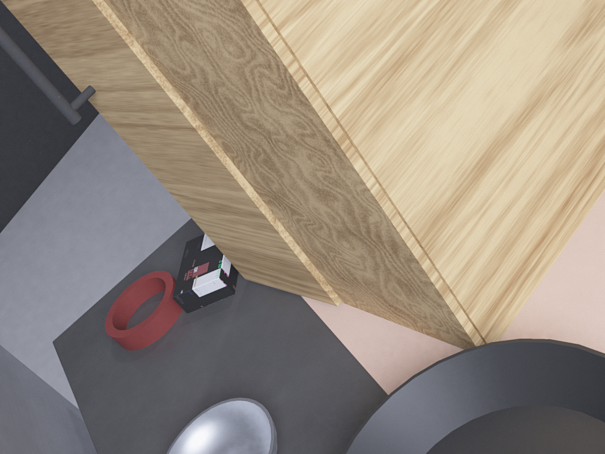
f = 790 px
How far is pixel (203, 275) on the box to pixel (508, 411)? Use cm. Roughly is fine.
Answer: Looks like 40 cm.
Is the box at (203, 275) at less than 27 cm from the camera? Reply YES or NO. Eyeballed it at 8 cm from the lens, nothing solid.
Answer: NO
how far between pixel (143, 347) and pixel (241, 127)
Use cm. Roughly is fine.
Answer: The distance is about 39 cm.
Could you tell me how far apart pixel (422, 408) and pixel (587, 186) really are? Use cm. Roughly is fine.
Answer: I'd say 23 cm.
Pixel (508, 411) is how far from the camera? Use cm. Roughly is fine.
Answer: 56 cm from the camera.
